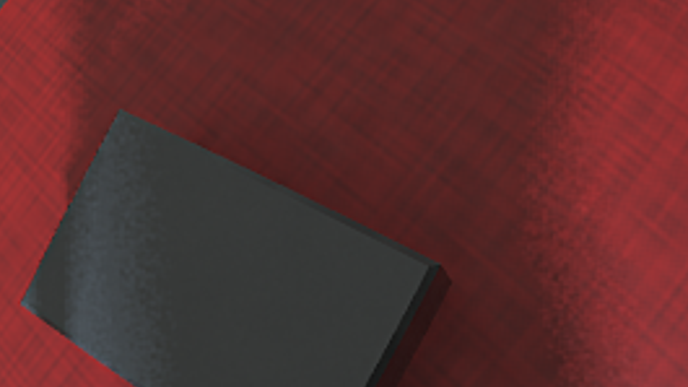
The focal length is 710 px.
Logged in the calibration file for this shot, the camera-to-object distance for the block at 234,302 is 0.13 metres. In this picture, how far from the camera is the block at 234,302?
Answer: 0.13 metres
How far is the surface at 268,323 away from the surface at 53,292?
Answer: 0.05 metres
